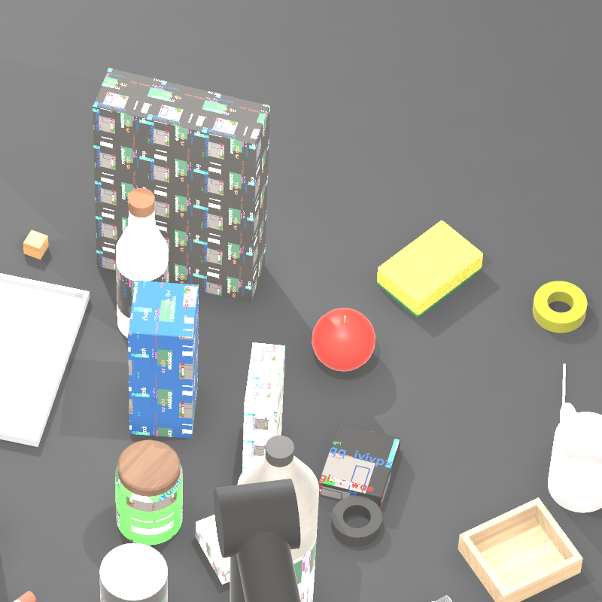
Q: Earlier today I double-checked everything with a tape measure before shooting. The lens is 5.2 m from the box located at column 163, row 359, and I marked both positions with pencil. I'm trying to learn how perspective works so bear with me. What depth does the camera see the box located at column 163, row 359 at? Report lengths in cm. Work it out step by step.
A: Depth = 520.0 cm, as given
No estimate is needed, so the answer is 520.0 cm.
